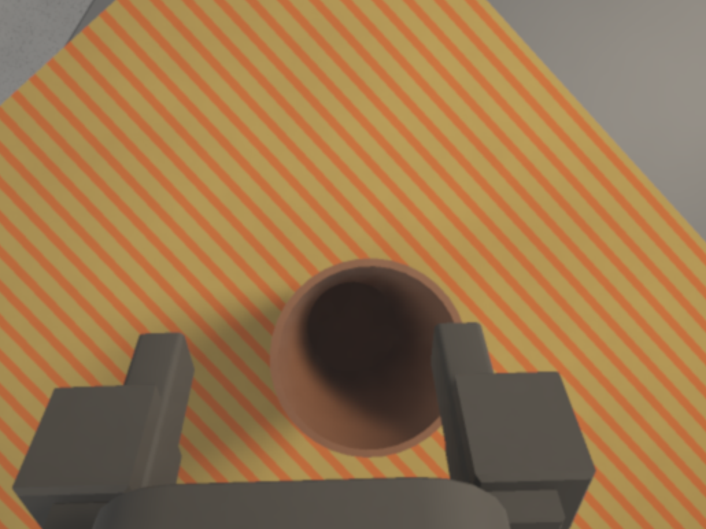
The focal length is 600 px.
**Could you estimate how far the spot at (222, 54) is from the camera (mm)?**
310 millimetres.

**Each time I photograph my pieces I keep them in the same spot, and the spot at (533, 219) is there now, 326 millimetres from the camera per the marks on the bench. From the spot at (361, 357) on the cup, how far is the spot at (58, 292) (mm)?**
162 millimetres.

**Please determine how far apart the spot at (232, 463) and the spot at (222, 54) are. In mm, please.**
217 millimetres.

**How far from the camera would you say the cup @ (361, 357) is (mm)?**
317 millimetres.

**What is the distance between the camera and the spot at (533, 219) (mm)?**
326 millimetres.

